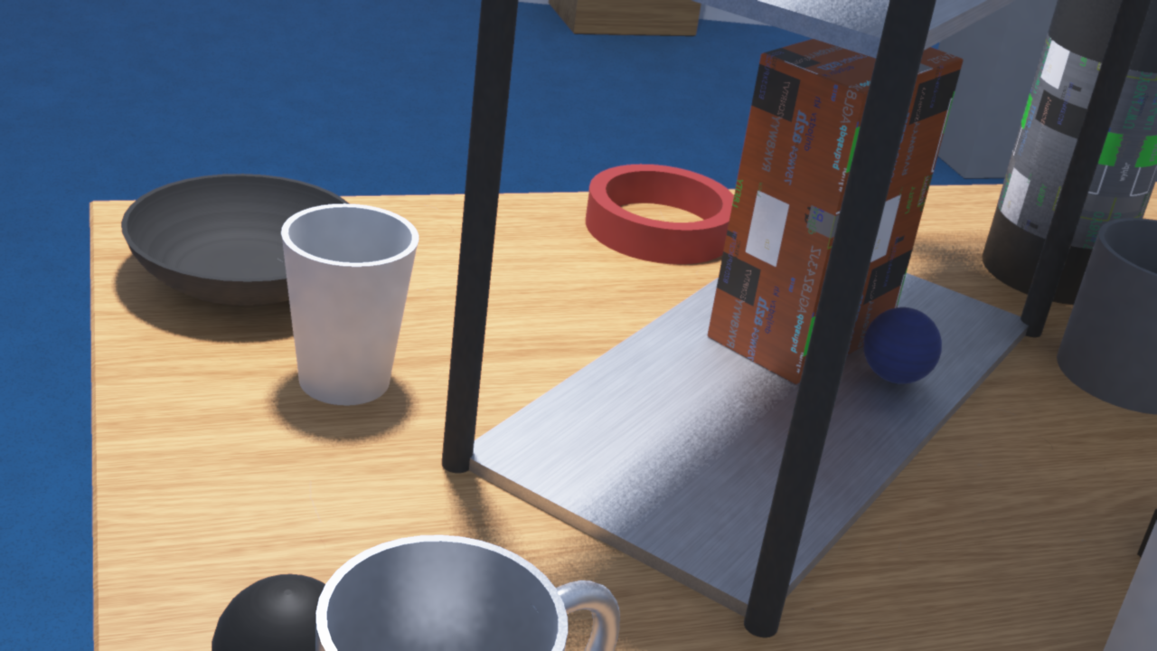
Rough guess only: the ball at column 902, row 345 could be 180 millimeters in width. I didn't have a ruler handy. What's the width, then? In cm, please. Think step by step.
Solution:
Depth ≈ 74.9 cm
Edge pixels: (864, 345), (941, 345)
Size in pixels = 941 − 864 = 77 px
Focal length ≈ 1410 px
True size = depth × size in pixels / focal length = 74.9 × 77 / 1410 = 4.1 cm
